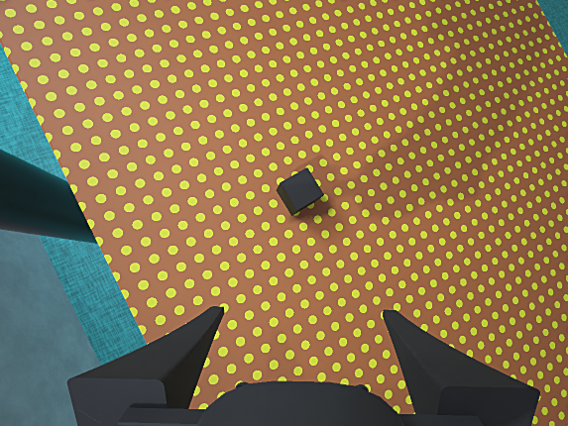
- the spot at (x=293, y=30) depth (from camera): 28 cm
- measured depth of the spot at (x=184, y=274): 23 cm
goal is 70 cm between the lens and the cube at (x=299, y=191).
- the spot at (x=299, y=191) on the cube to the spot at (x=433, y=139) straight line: 16 cm
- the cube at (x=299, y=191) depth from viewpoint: 23 cm
